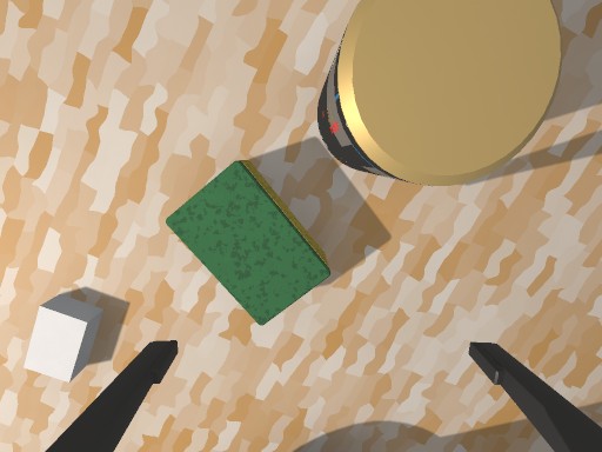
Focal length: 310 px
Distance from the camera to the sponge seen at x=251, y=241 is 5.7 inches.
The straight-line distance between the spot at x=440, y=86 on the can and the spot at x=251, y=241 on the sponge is 3.9 inches.
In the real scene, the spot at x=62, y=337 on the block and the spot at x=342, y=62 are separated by 7.9 inches, point to point.
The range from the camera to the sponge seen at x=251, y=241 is 5.7 inches.
